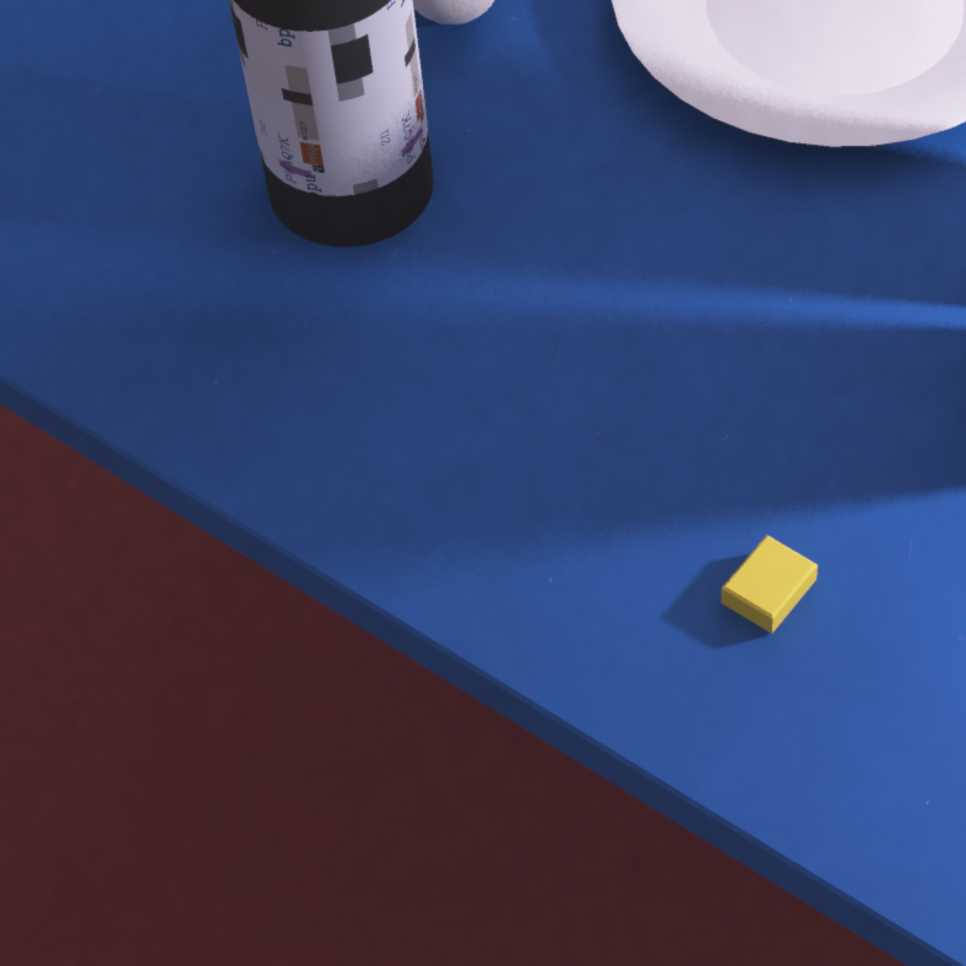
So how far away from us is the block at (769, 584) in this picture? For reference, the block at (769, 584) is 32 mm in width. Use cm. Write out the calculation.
Real size ≈ 3.2 cm (your figure)
Endpoints: (743, 563), (795, 605)
Apparent size = √((795 − 743)² + (605 − 563)²) = 67 px
Focal length ≈ 2440 px
Depth = focal length × real size ÷ apparent size = 2440 × 3.2 ÷ 67 = 116.5 cm
